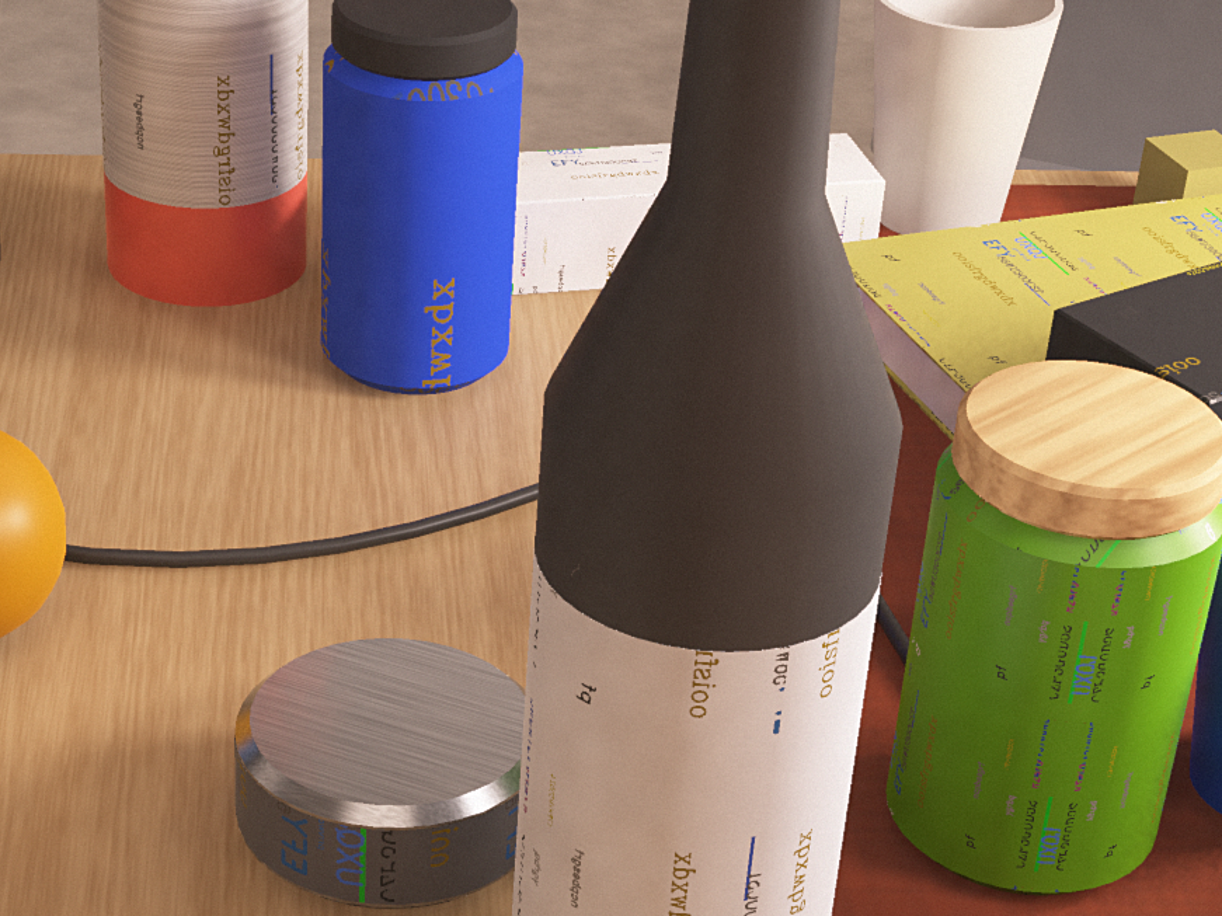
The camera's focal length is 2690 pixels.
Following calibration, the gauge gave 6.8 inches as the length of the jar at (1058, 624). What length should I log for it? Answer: 6.8 inches
